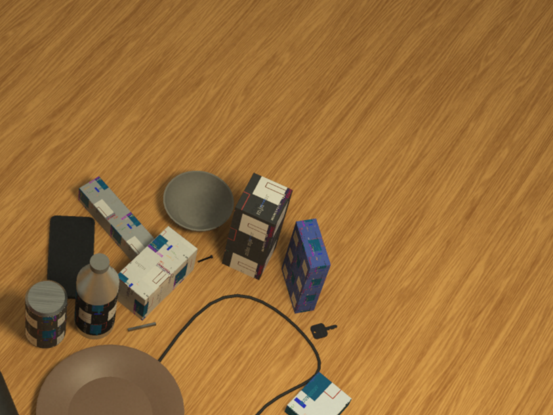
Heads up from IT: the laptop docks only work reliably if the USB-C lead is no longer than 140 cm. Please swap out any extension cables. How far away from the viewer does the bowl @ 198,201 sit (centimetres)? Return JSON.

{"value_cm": 251}

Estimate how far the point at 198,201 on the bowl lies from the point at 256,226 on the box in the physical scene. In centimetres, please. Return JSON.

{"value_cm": 23}

